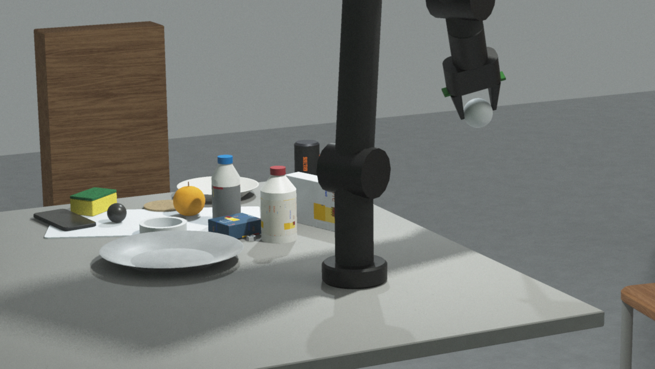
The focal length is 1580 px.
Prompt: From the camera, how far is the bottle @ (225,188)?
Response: about 312 centimeters

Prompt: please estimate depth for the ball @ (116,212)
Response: about 317 centimeters

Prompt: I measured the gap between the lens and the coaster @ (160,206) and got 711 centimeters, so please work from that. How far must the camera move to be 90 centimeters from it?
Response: 621 centimeters

